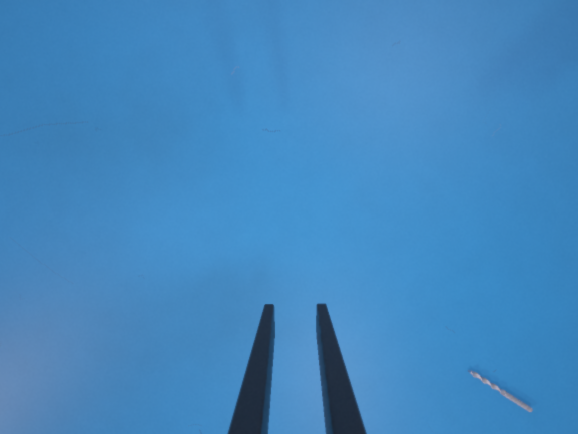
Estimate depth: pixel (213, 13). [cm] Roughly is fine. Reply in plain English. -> Measured from the camera, pixel (213, 13) is 16 cm away.
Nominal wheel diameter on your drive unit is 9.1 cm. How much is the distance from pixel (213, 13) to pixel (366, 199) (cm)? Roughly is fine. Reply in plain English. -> A straight line from pixel (213, 13) to pixel (366, 199) would be 12 cm long.
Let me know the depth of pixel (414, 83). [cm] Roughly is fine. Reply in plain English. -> Relative to the camera, pixel (414, 83) sits at a depth of 17 cm.
